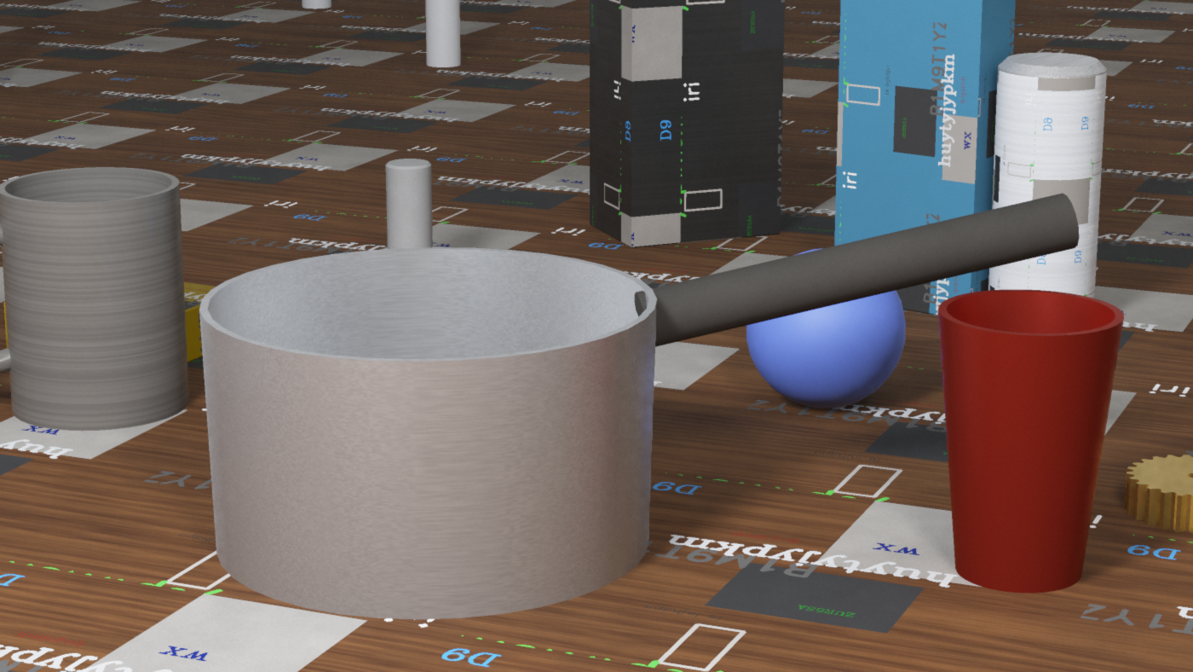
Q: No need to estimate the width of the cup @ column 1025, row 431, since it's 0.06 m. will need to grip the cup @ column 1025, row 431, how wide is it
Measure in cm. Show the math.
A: Actual span = 6.0 cm (from the question)
There's nothing to calculate: the width is 6.0 cm.
